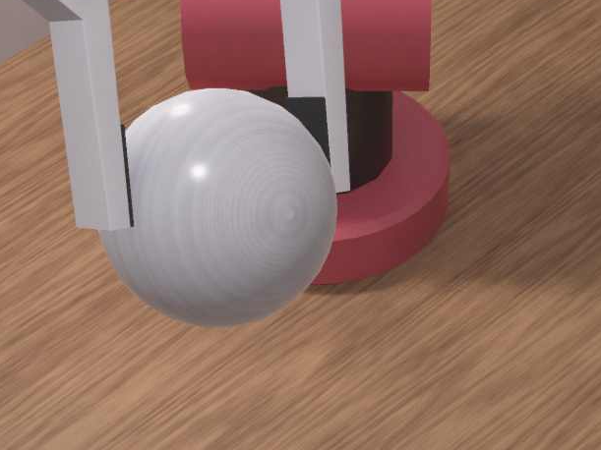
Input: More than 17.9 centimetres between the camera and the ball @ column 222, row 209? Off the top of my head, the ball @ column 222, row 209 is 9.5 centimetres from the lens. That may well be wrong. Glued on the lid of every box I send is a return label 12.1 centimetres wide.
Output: yes
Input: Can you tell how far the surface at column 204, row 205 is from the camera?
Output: 47.6 centimetres
